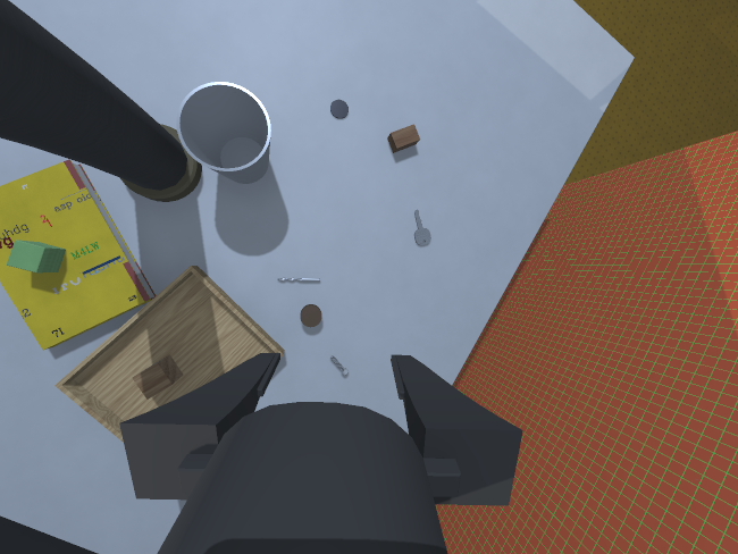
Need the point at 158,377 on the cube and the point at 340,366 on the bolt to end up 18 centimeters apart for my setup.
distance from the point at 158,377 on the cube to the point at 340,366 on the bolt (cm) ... 22
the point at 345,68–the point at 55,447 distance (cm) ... 60
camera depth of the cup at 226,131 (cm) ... 33
